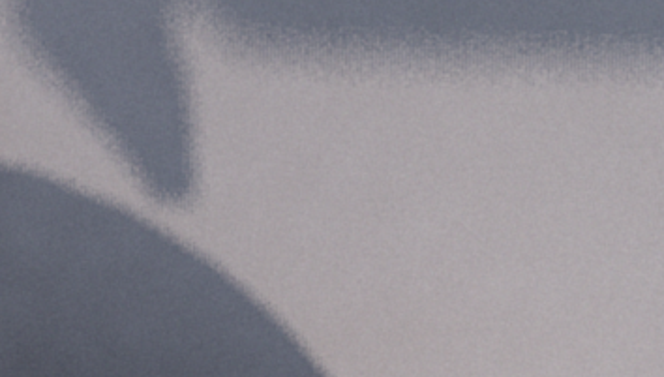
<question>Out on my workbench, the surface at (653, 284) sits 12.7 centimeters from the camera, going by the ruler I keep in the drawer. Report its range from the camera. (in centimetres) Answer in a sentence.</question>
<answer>No need to estimate: it's 12.7 centimeters.</answer>
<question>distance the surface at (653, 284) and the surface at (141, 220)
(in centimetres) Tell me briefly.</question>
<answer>6 centimeters</answer>
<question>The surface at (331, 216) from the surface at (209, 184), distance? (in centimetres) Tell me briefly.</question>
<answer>Straight line: 1.4 centimeters.</answer>
